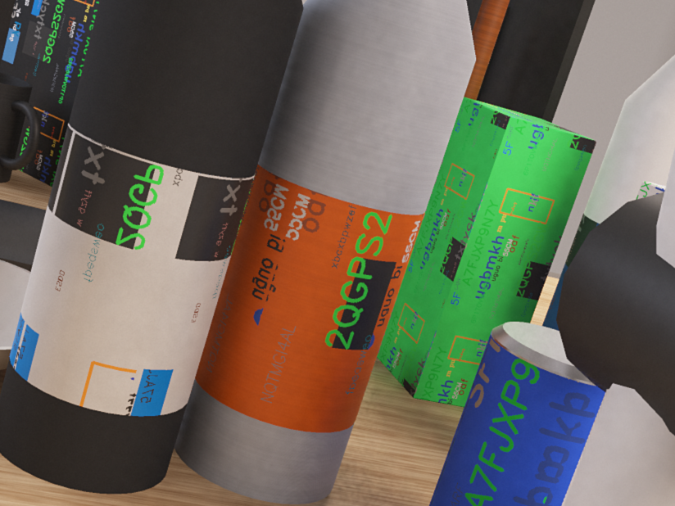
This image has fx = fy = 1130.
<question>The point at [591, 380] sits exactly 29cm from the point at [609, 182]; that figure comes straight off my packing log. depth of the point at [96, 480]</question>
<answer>49cm.</answer>
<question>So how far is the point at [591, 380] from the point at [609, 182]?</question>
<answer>29cm.</answer>
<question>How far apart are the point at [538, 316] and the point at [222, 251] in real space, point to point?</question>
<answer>68cm.</answer>
